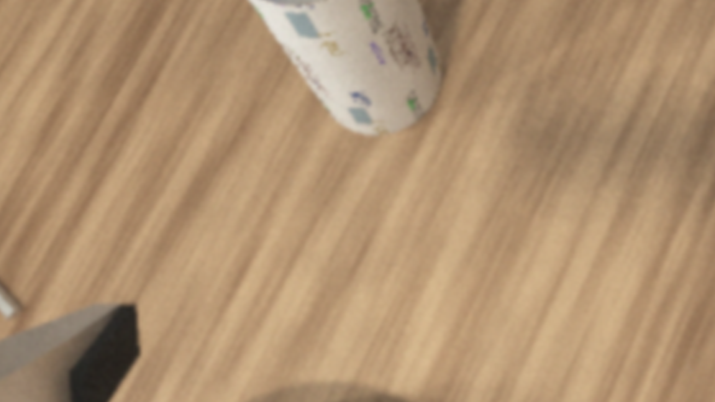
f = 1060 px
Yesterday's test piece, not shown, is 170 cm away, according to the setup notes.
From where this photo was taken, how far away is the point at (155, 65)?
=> 48.4 cm
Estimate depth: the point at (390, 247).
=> 43.8 cm
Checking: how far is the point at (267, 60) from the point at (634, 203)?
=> 17.2 cm
